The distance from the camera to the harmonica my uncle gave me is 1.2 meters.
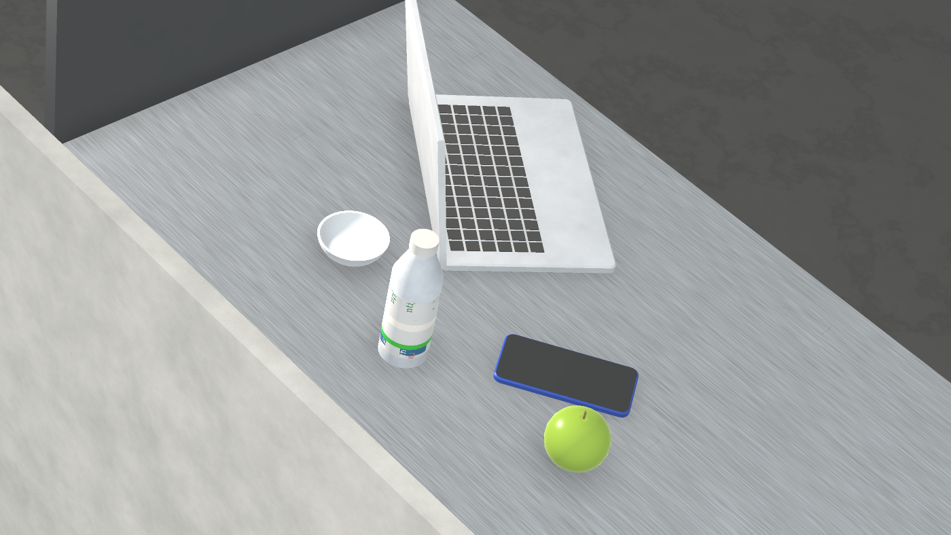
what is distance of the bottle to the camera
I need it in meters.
approx. 2.09 meters
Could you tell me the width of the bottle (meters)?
approx. 0.05 meters
